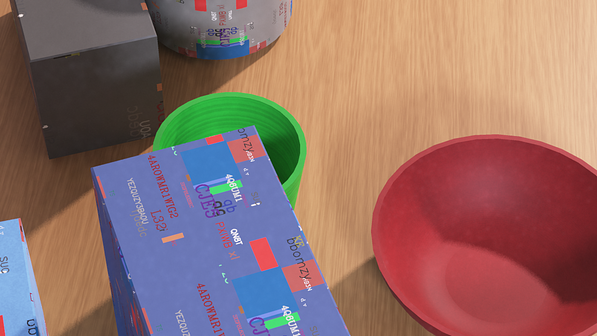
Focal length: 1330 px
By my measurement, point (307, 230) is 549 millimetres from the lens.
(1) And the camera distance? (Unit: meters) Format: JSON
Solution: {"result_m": 0.549}
